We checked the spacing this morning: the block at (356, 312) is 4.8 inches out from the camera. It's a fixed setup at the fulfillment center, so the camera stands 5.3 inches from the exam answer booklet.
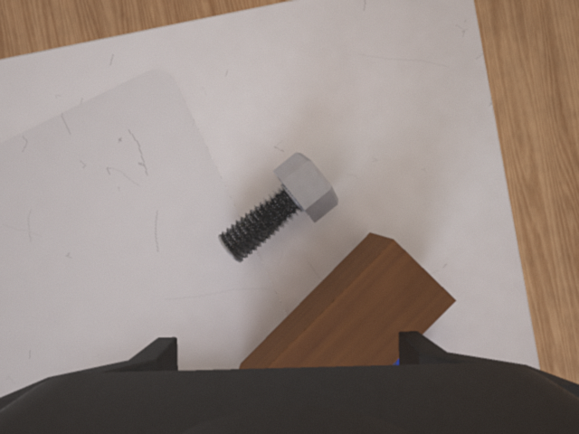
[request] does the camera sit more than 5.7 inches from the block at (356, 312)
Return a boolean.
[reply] False
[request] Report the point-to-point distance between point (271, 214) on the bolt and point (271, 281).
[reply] 1.5 inches
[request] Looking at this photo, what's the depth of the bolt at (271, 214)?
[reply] 5.6 inches
